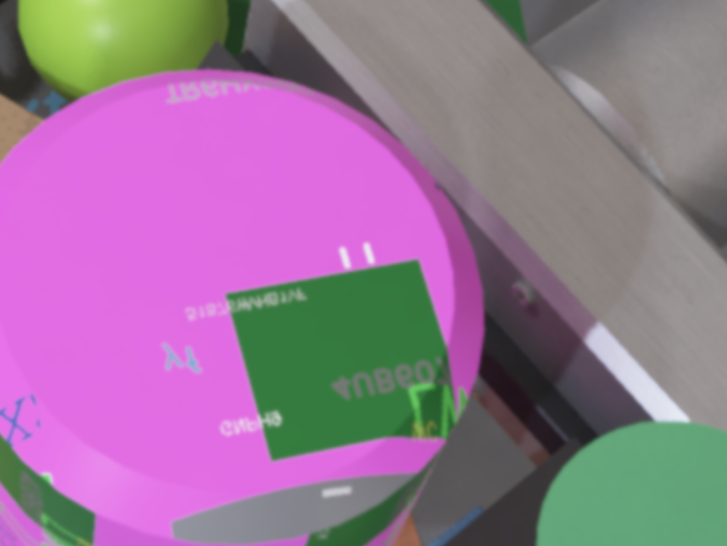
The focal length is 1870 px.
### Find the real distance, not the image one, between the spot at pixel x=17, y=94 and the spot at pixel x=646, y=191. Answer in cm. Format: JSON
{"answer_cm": 31.9}

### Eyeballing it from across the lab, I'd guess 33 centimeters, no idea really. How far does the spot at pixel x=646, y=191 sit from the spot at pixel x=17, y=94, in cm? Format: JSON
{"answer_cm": 31.9}

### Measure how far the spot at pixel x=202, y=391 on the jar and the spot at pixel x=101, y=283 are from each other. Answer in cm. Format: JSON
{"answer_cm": 2.3}

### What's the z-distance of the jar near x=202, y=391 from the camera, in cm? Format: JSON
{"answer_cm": 27.3}

